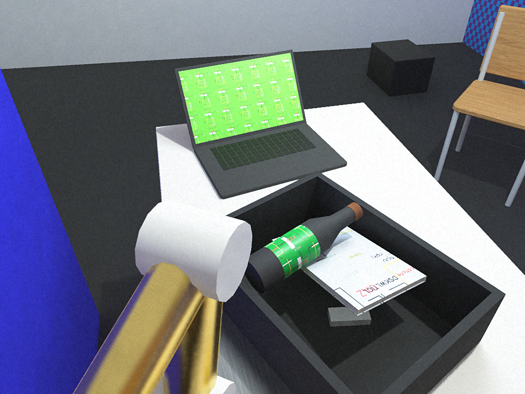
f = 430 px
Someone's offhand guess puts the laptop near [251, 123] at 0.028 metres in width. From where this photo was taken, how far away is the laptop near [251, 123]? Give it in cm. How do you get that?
Real span ≈ 34.2 cm
Opposite edges: (190, 136), (303, 106)
Span in the image = √((303 − 190)² + (136 − 106)²) = 117 px
Depth = focal length × real span / span in the image = 430 × 34.2 / 117 = 125.7 cm
